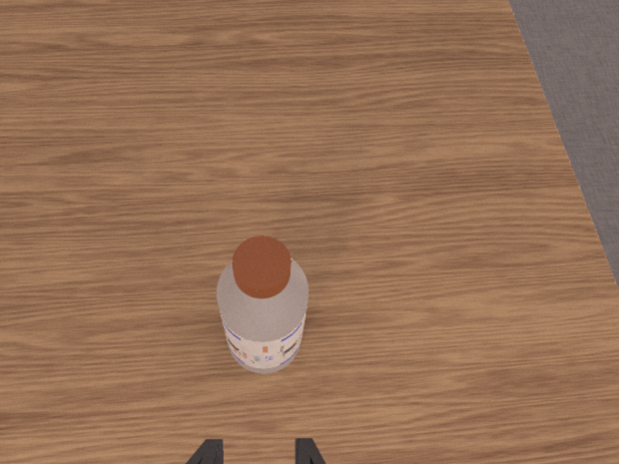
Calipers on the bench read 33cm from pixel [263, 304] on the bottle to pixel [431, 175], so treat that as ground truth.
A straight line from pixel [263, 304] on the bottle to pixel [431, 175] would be 33cm long.
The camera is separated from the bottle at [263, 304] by 39.5cm.
